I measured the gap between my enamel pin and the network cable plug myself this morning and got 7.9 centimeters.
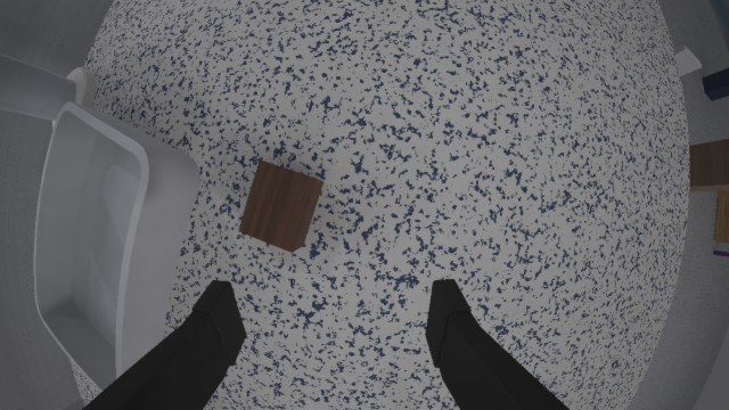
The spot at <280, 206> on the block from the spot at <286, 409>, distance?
Around 18.2 centimeters.
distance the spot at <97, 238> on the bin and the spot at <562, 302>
Around 44.8 centimeters.
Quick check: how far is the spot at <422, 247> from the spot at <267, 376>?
Around 16.6 centimeters.
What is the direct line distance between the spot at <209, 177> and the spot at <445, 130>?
Around 18.2 centimeters.
